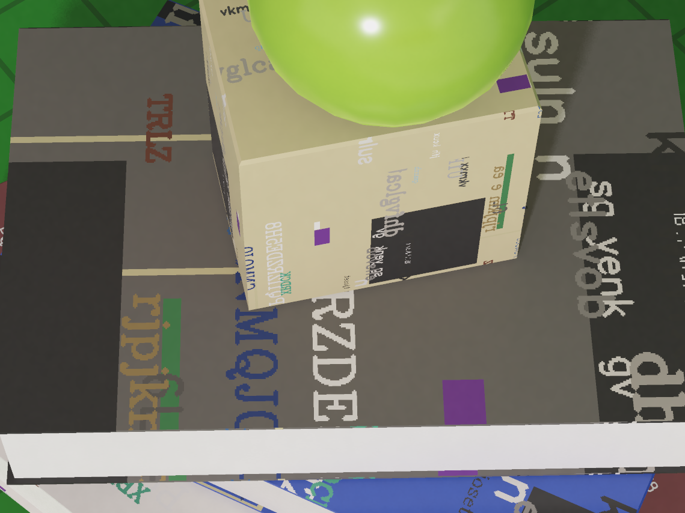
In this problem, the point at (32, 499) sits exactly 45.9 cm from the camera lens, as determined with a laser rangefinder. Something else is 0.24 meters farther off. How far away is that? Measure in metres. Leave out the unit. 0.699
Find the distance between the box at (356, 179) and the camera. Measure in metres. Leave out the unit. 0.372
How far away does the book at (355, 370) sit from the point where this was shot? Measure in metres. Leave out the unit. 0.401
